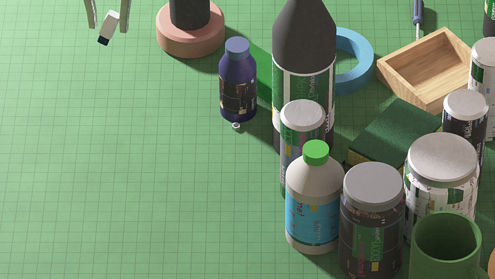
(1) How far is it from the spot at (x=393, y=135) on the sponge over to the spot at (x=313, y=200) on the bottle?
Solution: 0.2 m.
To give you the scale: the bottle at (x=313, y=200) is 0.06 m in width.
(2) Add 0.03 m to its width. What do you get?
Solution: 0.09 m.
